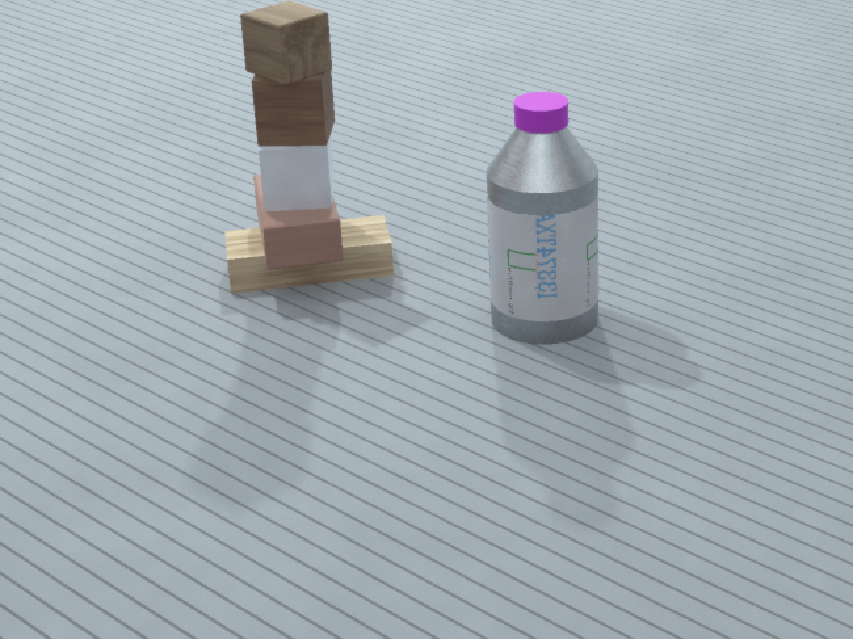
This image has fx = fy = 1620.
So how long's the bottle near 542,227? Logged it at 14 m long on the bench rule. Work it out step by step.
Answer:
14 m can't be right, so I'll go by the picture.
Depth: about 90.5 cm
Endpoints: (542, 92), (542, 344)
Apparent size = 344 - 92 = 252 px
Physical size = depth * apparent size / focal length = 90.5 * 252 / 1620 = 14.1 cm
